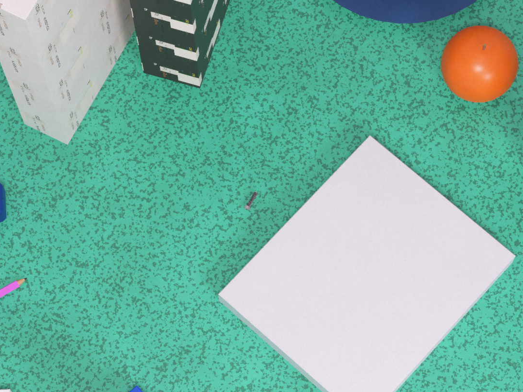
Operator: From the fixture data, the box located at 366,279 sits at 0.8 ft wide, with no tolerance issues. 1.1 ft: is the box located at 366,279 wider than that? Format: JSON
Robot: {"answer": false}
